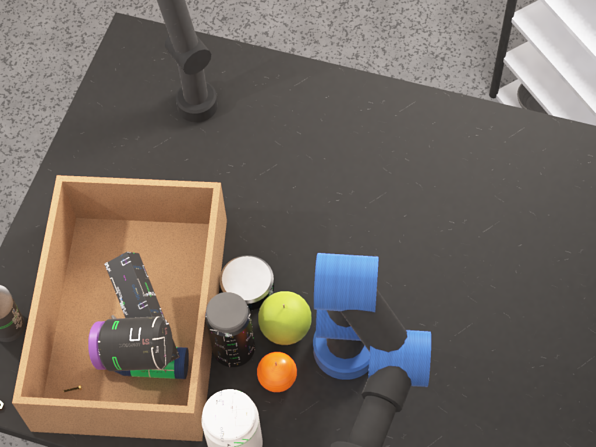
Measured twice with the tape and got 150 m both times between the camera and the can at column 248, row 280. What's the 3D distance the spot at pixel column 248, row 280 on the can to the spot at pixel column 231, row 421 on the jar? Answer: Approximately 0.28 m
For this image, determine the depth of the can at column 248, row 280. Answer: It looks closer to 1.87 m, so I'd double-check that 150 m.
